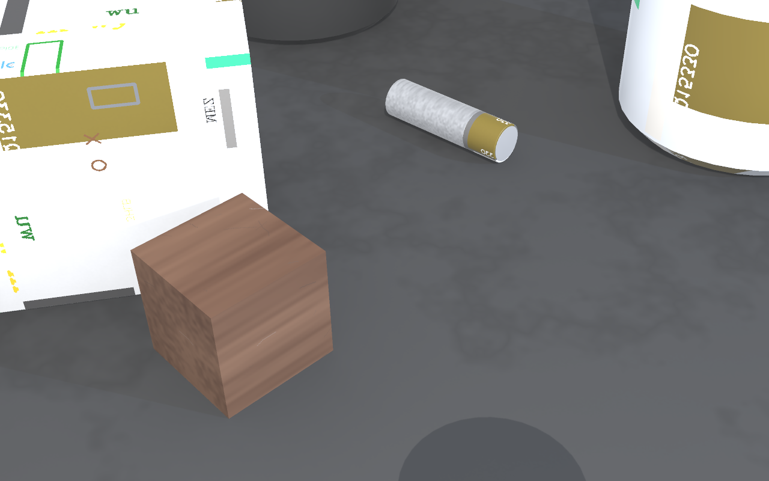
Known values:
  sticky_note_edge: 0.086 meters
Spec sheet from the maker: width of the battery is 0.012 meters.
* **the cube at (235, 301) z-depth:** 0.205 meters
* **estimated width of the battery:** 0.012 meters
